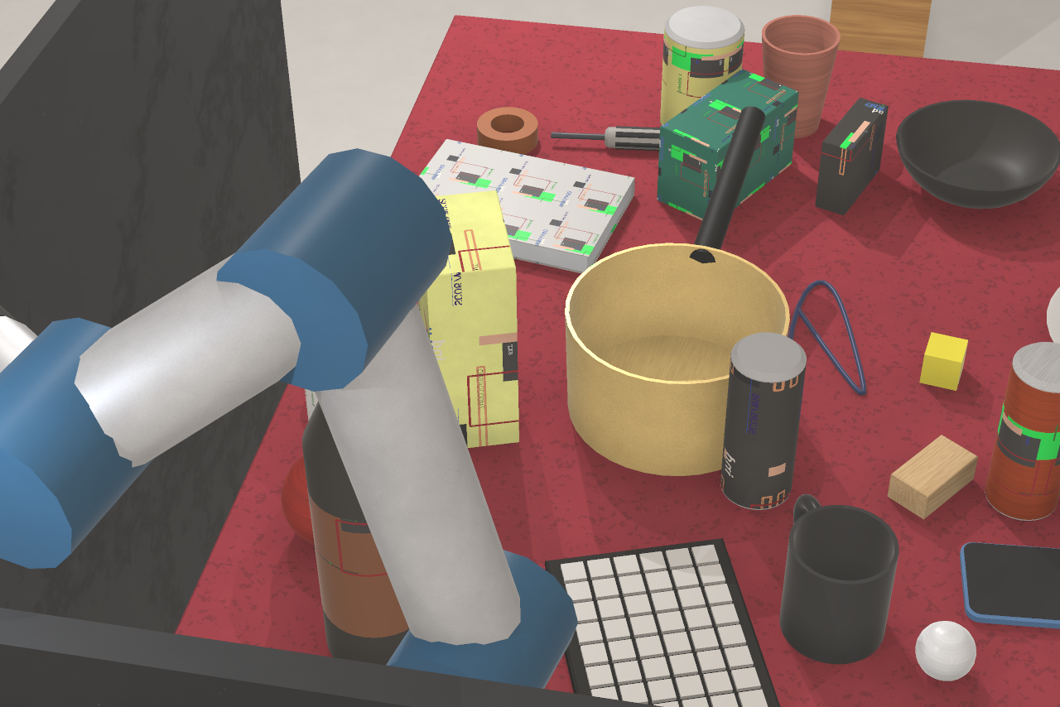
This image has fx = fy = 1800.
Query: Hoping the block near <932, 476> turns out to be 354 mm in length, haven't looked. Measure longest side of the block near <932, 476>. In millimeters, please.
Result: 66 mm
